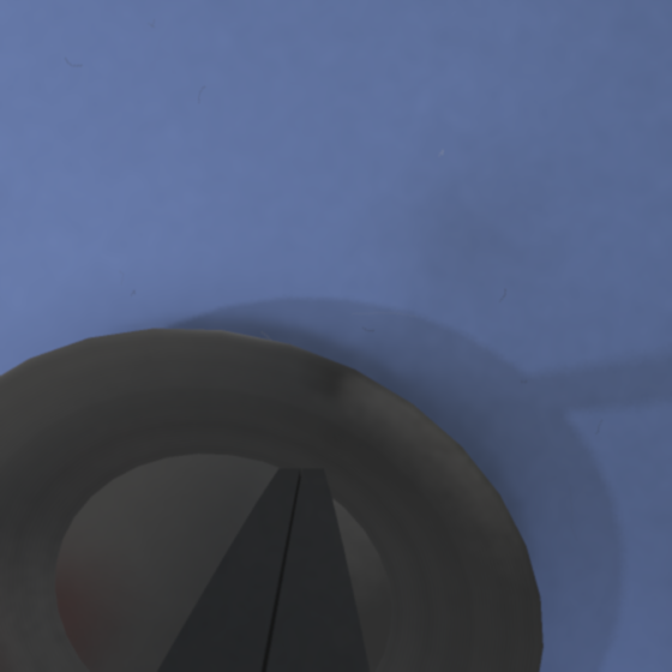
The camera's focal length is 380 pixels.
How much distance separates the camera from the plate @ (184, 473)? 16 cm
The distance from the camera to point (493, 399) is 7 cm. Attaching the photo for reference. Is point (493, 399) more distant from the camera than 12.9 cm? No
